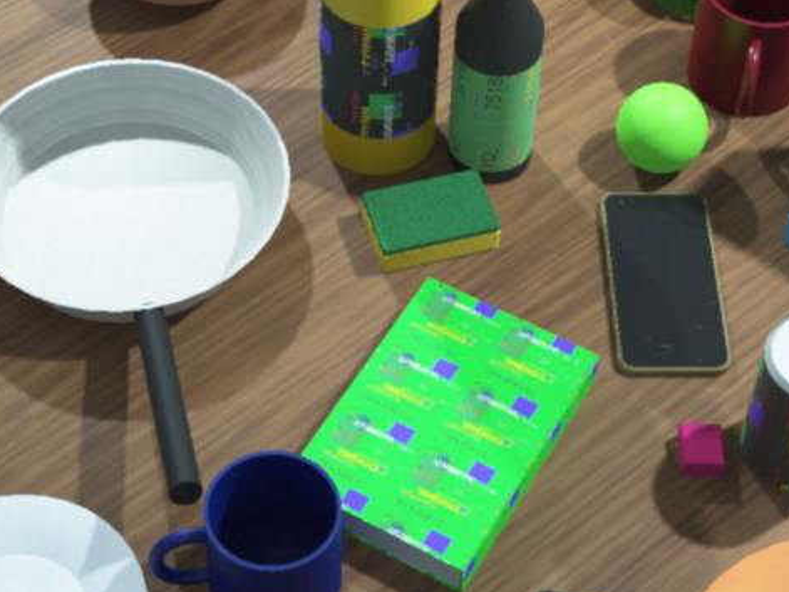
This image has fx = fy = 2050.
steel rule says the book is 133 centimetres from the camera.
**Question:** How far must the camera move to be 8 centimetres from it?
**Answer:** 125 centimetres.

